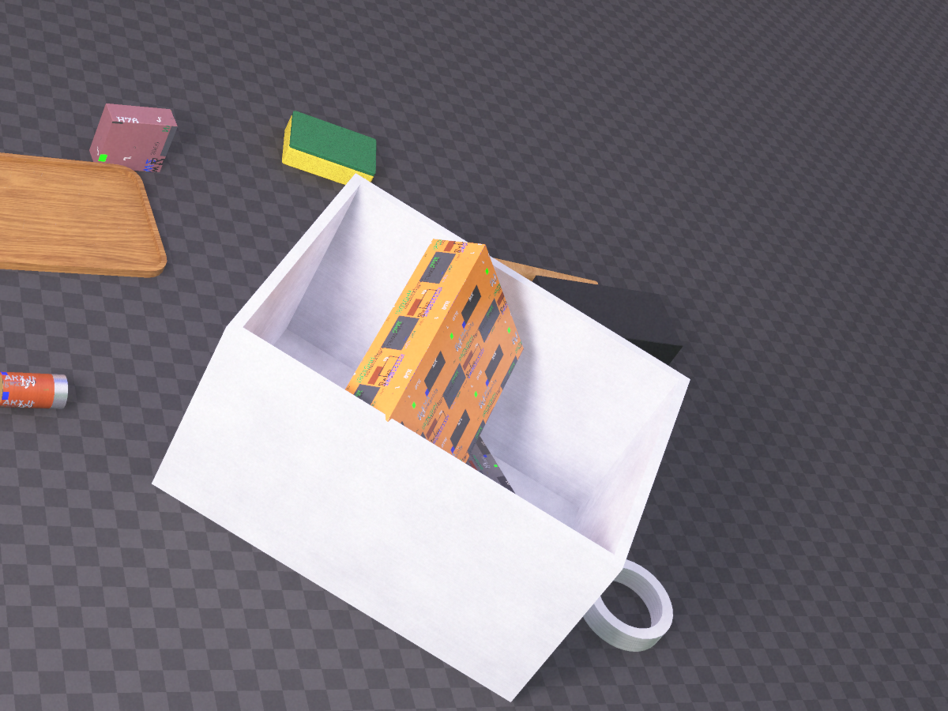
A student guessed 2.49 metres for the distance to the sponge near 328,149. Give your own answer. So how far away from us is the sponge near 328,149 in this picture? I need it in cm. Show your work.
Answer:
True size ≈ 11.8 cm
Edge pixels: (284, 135), (375, 166)
Size in the image = √((375 - 284)² + (166 - 135)²) = 96 px
Focal length ≈ 1510 px
Distance = focal length × true size / size in the image = 1510 × 11.8 / 96 = 185.6 cm
